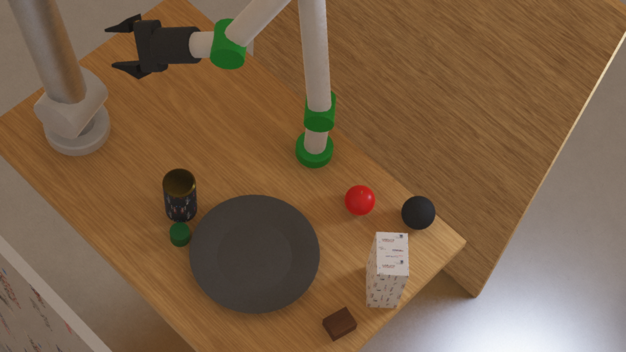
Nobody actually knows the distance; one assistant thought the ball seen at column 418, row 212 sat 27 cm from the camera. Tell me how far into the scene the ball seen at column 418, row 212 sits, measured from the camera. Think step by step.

Actual size ≈ 6.9 cm
Edge pixels: (406, 200), (430, 224)
Size in the image = √((430 − 406)² + (224 − 200)²) = 34 px
Focal length ≈ 1020 px
Distance = focal length × actual size / size in the image = 1020 × 6.9 / 34 = 207.0 cm
